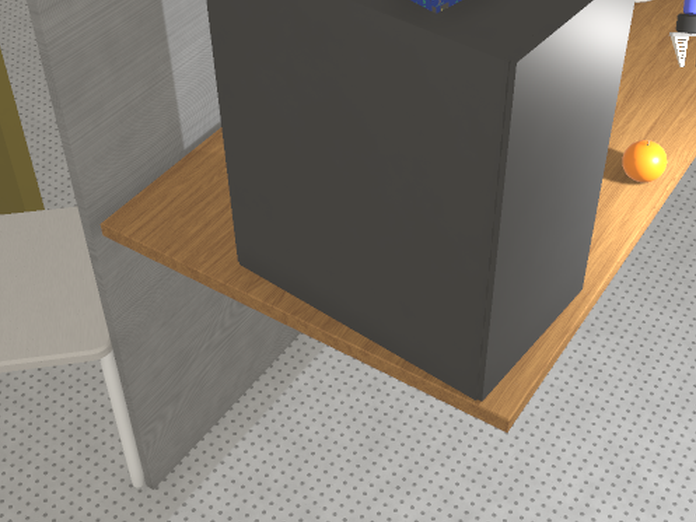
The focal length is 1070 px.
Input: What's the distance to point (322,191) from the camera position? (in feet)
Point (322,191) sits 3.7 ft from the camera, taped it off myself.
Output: 3.7 ft
